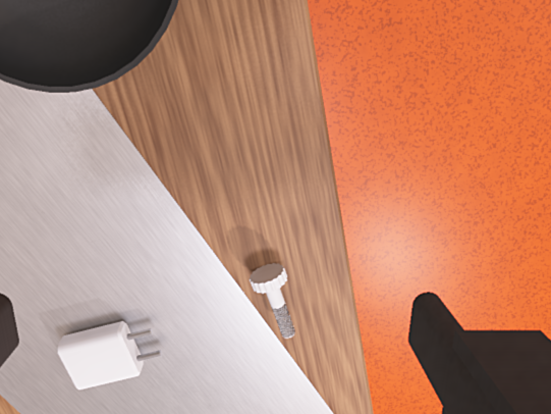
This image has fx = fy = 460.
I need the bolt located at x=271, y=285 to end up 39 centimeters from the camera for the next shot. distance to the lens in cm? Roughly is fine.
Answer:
29 centimeters
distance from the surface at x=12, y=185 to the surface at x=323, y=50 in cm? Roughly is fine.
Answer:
89 centimeters
